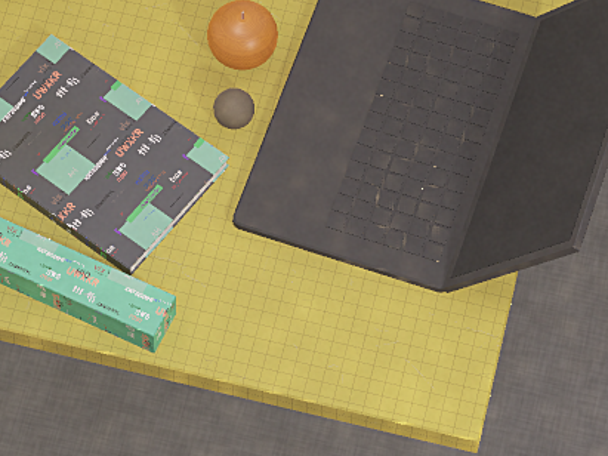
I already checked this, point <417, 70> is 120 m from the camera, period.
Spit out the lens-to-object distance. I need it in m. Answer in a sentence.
120 m can't be right. It looks like about 2.8 m.
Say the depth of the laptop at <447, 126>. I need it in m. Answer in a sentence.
The camera is 2.78 m from the laptop at <447, 126>.
